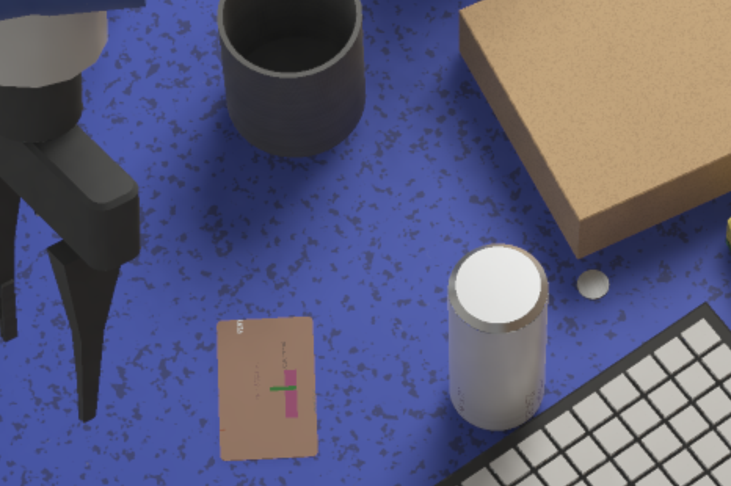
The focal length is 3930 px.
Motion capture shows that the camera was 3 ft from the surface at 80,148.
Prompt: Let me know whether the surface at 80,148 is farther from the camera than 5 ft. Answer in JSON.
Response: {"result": false}

